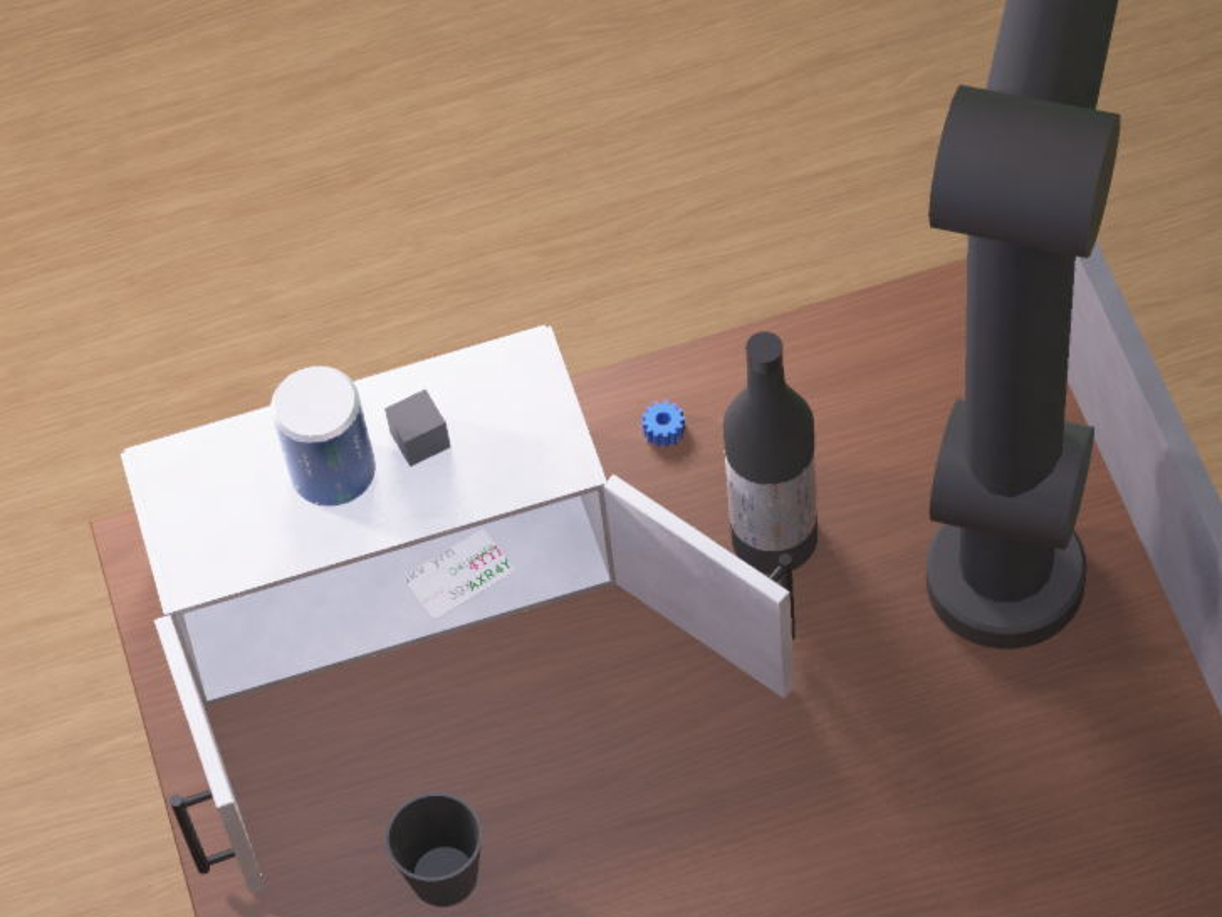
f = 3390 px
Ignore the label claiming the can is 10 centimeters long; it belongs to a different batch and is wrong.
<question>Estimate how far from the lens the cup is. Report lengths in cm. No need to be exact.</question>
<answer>288</answer>
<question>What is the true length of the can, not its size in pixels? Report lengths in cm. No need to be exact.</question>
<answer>12</answer>
